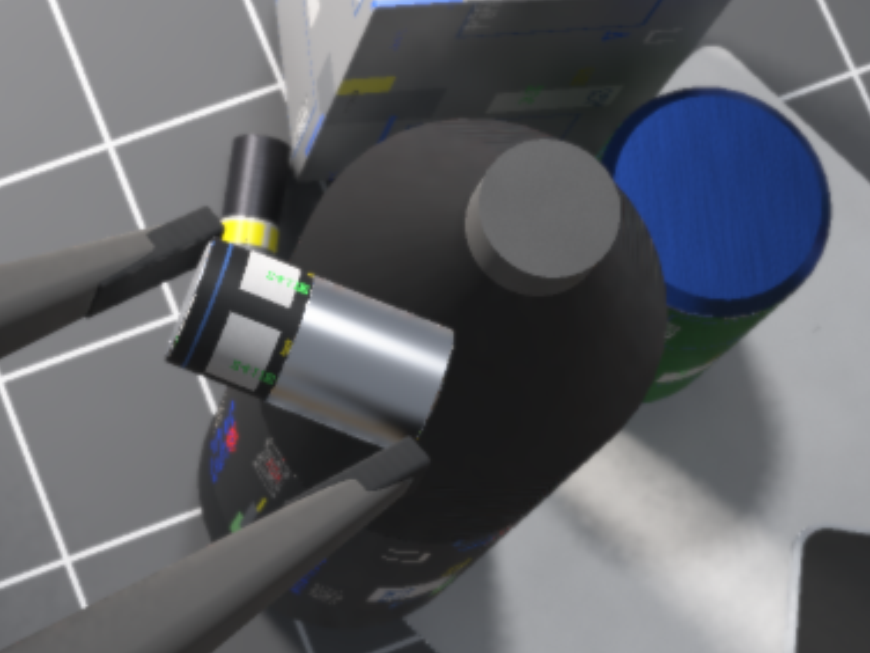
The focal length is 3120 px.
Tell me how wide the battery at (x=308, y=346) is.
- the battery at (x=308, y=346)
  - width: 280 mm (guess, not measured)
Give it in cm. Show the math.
Depth ≈ 59.5 cm
Edges: (287, 409), (336, 284)
Span in pixels = √((336 - 287)² + (409 - 284)²) = 134 px
Actual span = depth × span in pixels / focal length = 59.5 × 134 / 3120 = 2.6 cm
